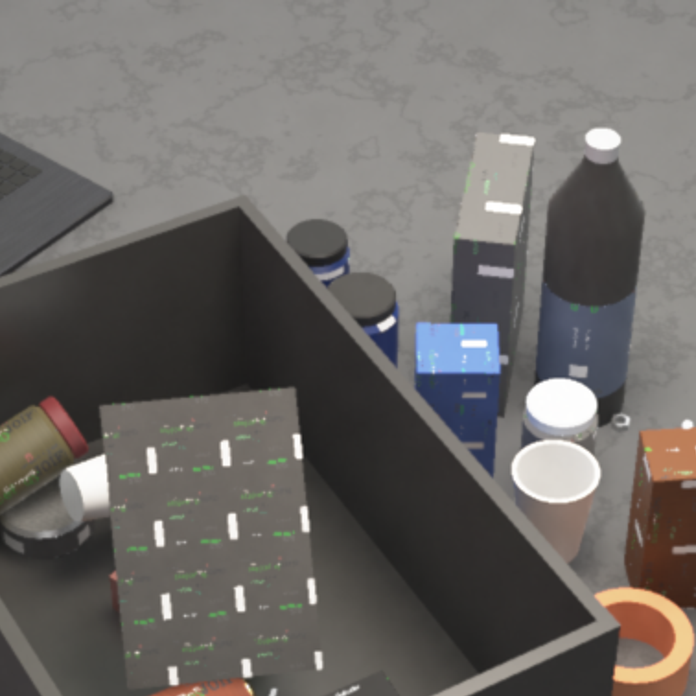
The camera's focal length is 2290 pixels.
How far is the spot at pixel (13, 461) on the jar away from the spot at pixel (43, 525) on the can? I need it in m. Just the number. 0.07
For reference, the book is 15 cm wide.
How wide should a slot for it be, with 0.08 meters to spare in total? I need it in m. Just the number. 0.23
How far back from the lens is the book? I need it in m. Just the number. 1.79
